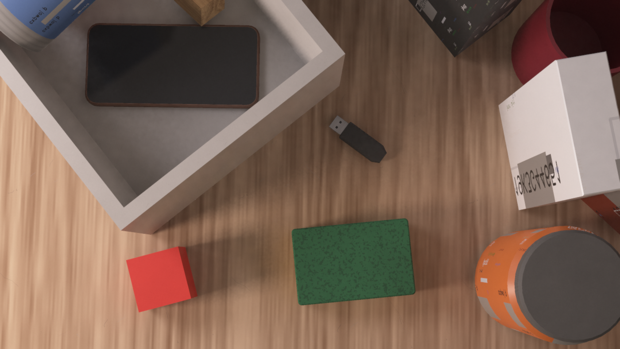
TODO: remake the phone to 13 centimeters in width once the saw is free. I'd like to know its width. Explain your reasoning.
Distance from the camera ≈ 74.4 cm
Edges: (171, 107), (173, 24)
Span in the image = √((173 - 171)² + (107 - 24)²) = 83 px
Focal length ≈ 900 px
Real span = distance from the camera · span in the image / focal length = 74.4 · 83 / 900 = 6.9 cm
